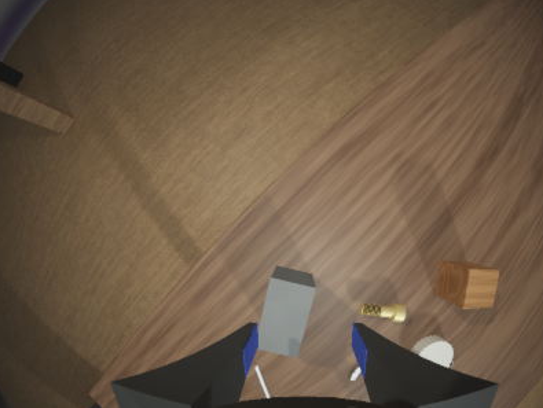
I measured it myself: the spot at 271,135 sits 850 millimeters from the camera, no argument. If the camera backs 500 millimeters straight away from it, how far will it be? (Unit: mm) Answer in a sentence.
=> It works out to 1350 millimeters.
